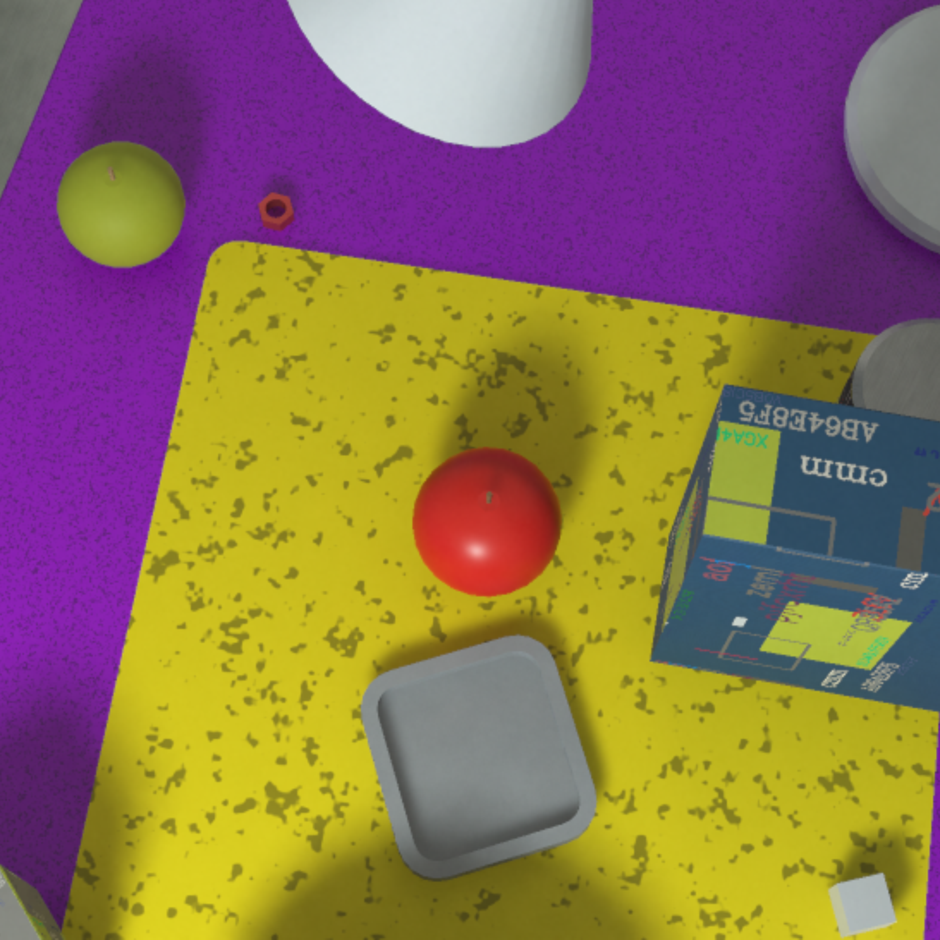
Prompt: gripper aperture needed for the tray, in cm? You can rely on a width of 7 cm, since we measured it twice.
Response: 7 cm

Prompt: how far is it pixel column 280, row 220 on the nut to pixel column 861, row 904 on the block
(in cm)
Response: 32.9 cm

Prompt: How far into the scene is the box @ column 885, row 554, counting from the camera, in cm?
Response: 58.8 cm

